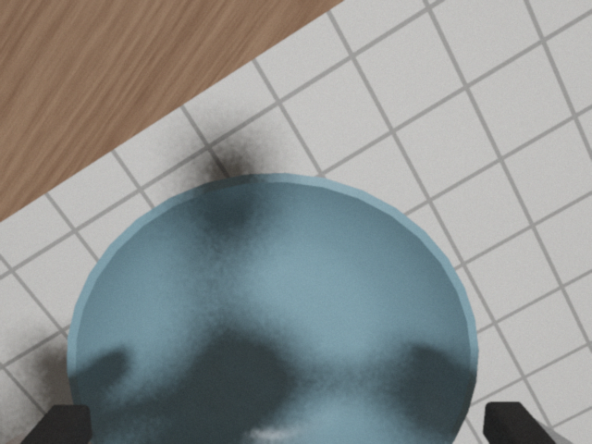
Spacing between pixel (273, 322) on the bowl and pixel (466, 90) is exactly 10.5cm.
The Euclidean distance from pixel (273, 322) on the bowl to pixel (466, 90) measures 10.5cm.
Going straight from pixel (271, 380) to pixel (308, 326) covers 2.6cm.
